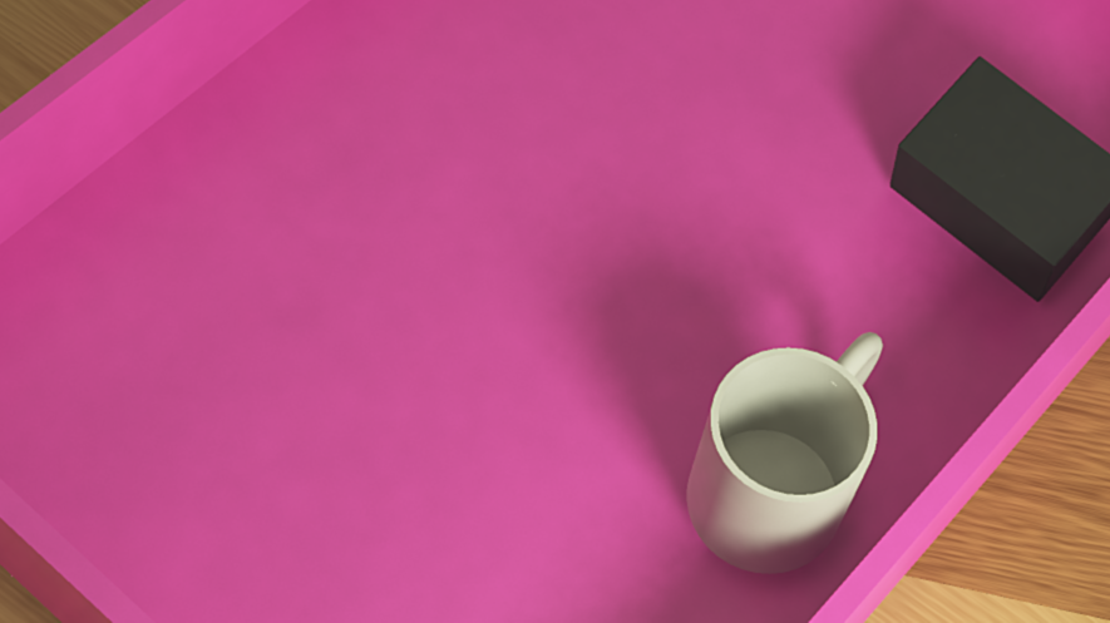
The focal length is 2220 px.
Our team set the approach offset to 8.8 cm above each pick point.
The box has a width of 9.4 cm.
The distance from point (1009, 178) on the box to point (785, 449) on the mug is 16 cm.
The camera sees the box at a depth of 100.8 cm.
